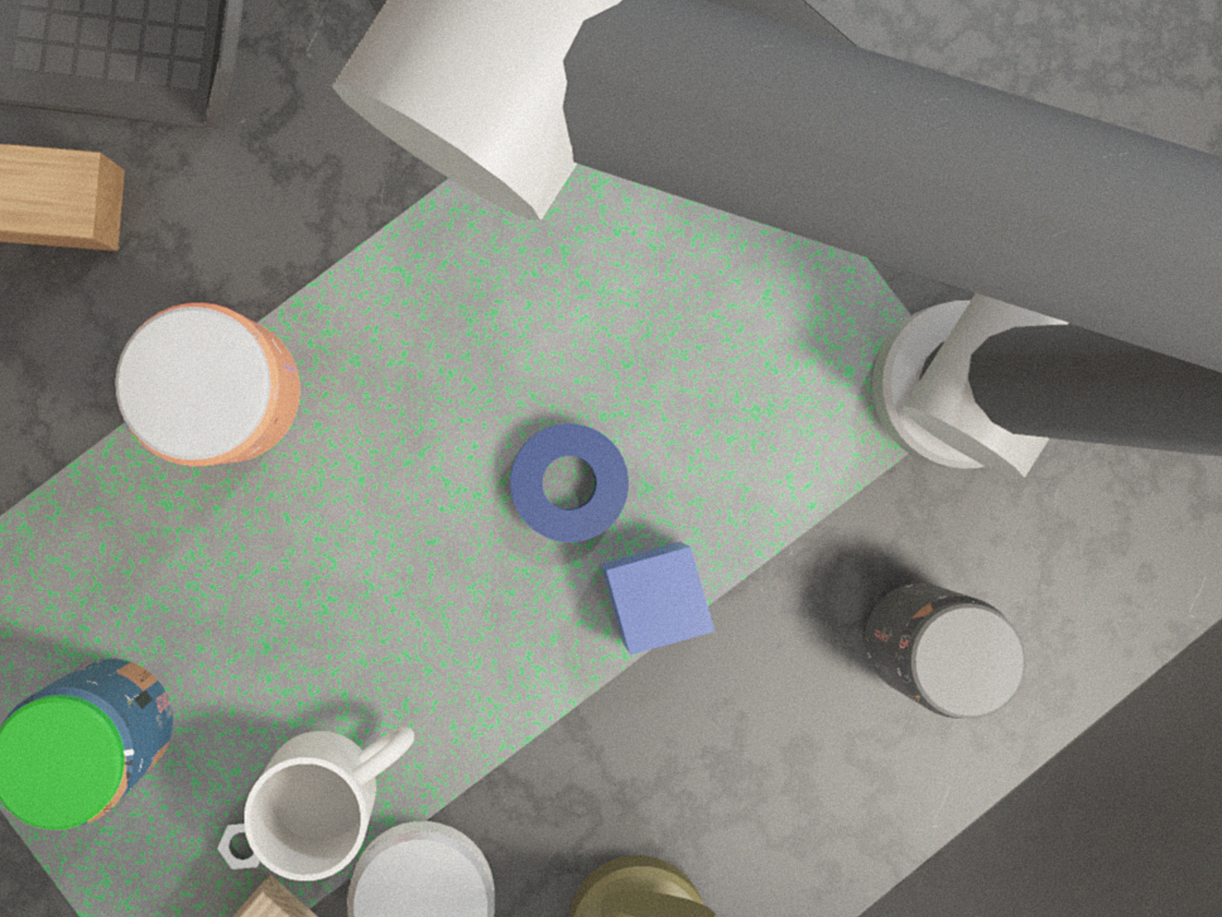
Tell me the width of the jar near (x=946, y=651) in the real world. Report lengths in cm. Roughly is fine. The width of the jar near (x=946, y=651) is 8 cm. 8
